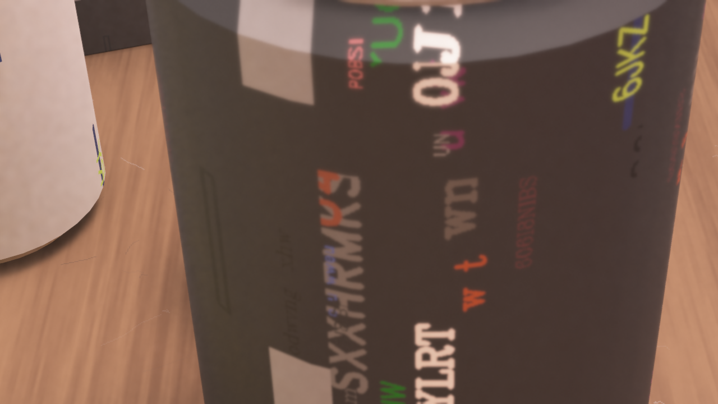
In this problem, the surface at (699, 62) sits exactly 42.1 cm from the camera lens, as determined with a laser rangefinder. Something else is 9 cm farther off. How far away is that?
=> 51.1 cm
